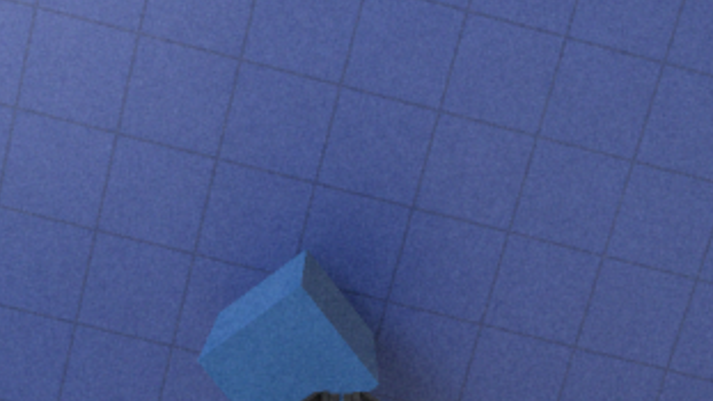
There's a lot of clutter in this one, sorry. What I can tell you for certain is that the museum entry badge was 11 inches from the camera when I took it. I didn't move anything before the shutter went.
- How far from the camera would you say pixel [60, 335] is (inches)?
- I'd estimate 8.4 inches.
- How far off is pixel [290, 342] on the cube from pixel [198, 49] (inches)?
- They're about 3.3 inches apart.
